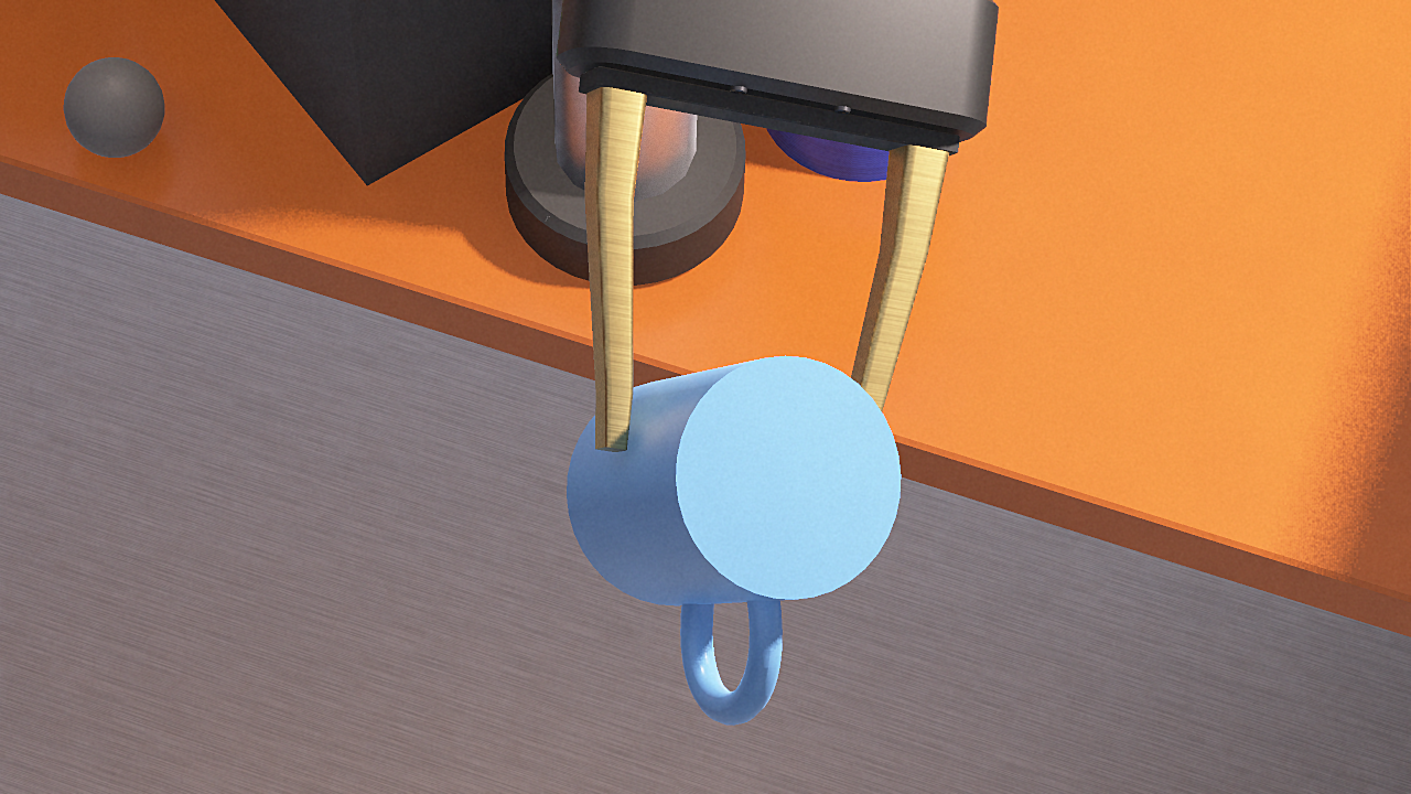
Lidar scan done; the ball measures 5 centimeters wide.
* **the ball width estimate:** 5 centimeters.
